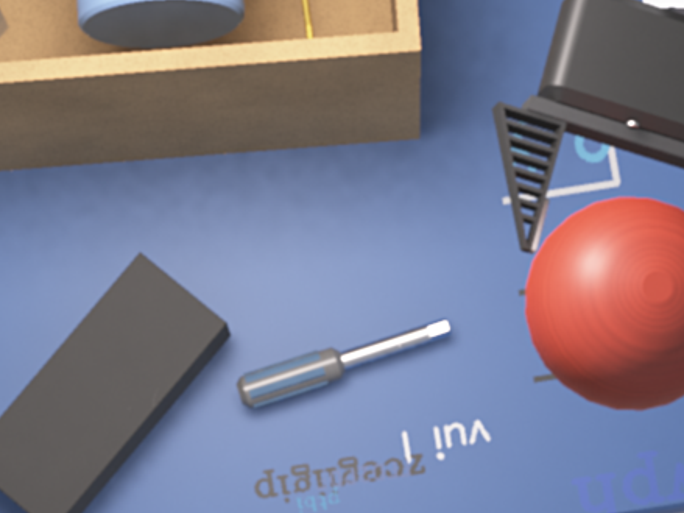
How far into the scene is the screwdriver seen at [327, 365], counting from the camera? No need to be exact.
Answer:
1.51 meters
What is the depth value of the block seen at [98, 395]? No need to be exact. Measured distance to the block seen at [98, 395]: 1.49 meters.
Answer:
1.49 meters
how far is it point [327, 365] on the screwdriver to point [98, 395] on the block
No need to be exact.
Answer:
0.11 meters
